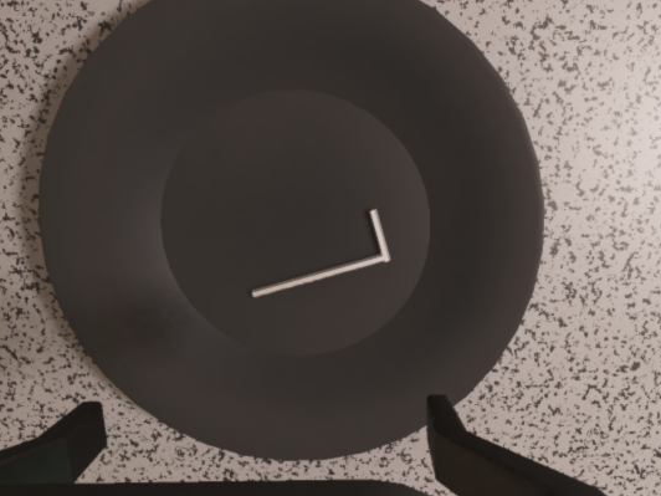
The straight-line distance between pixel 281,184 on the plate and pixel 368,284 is 5.6 centimetres.
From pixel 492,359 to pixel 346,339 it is 6.3 centimetres.
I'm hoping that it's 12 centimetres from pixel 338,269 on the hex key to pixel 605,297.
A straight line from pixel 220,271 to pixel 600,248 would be 16.4 centimetres long.
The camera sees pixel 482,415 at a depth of 23.6 centimetres.
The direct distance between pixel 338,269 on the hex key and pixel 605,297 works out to 11.9 centimetres.
